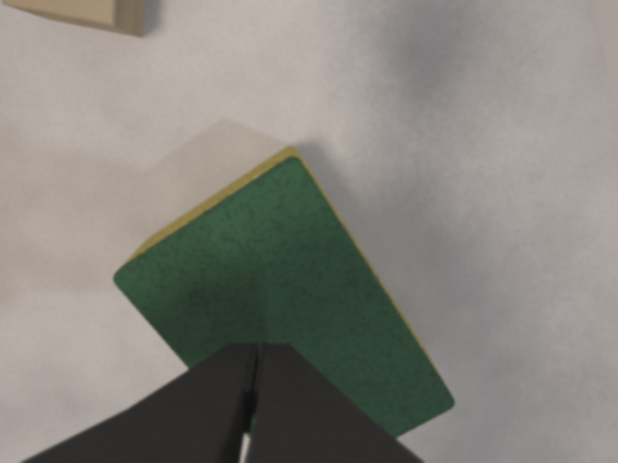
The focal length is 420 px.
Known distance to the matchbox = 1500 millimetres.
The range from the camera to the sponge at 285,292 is 118 millimetres.
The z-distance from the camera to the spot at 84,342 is 154 millimetres.
